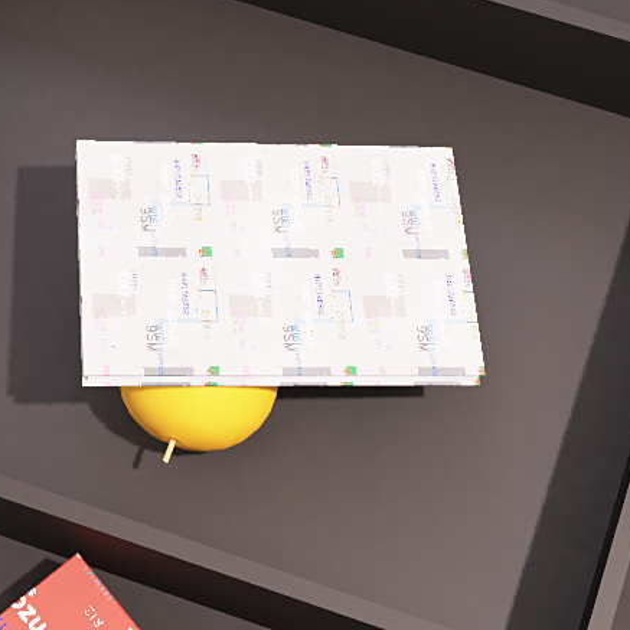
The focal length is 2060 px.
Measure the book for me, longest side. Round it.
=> 17cm
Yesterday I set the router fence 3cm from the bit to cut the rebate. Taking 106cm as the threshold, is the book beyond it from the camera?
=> nope
